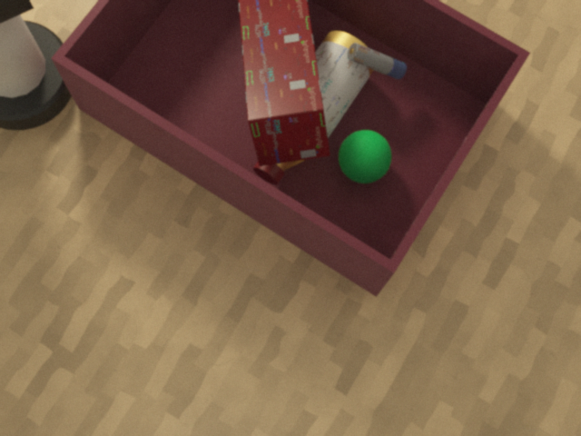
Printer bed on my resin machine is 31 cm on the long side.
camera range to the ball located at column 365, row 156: 81.9 cm
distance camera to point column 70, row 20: 91.2 cm
